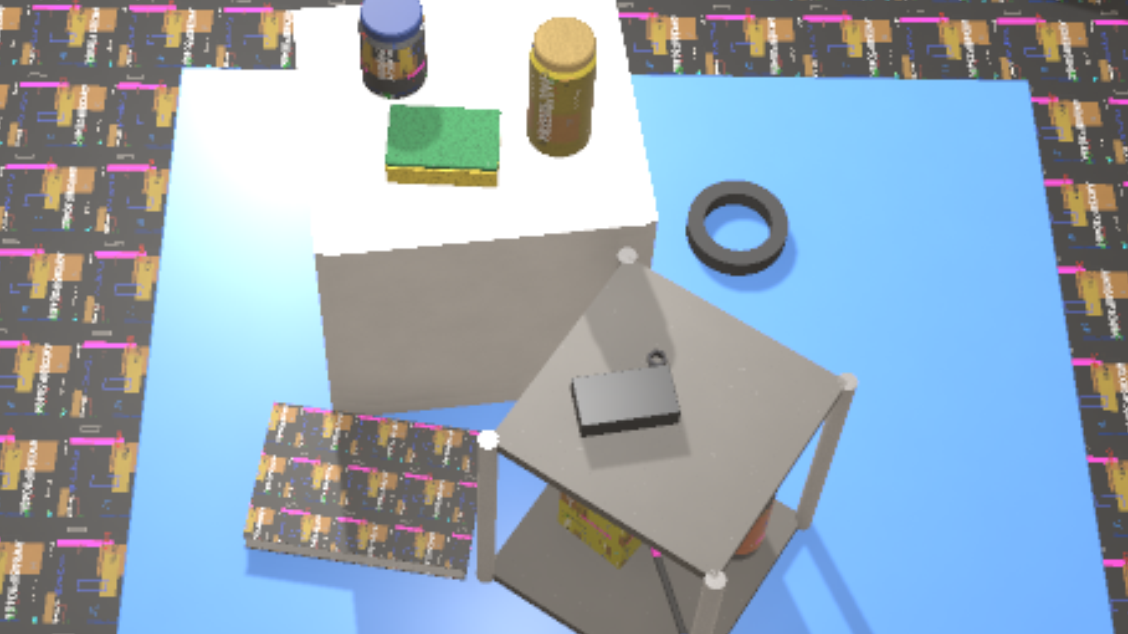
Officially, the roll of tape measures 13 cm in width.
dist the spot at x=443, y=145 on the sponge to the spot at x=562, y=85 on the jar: 17 cm
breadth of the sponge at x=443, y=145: 12 cm
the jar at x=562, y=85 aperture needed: 7 cm
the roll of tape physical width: 13 cm
